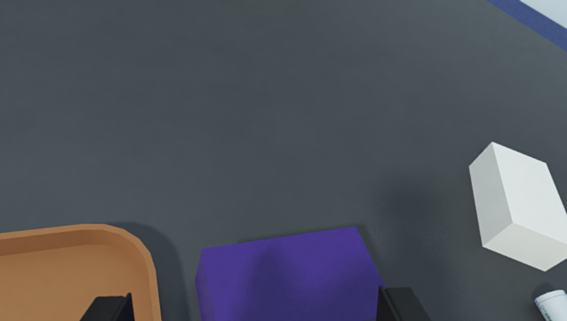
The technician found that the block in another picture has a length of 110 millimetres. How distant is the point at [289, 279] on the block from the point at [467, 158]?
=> ~275 millimetres
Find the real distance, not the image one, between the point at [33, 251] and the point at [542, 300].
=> ~332 millimetres
